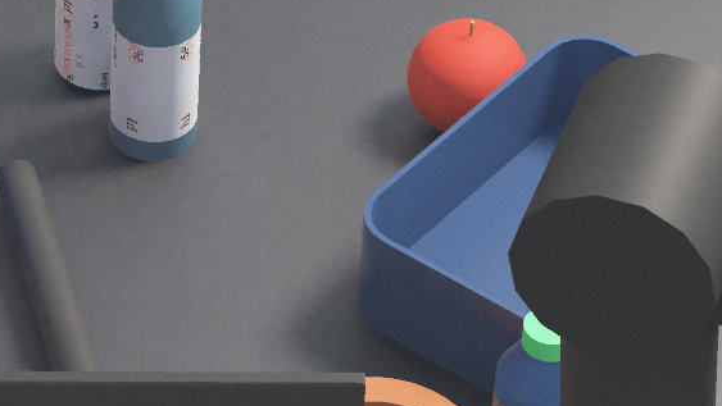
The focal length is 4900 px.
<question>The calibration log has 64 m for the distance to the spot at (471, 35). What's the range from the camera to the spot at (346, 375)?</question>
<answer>around 2.05 m</answer>
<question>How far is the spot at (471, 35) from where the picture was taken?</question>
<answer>Roughly 2.87 m. The 64 m figure must have the wrong number or unit.</answer>
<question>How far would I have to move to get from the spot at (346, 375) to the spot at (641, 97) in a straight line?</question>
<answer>around 0.23 m</answer>
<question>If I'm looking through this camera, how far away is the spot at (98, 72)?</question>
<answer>around 2.9 m</answer>
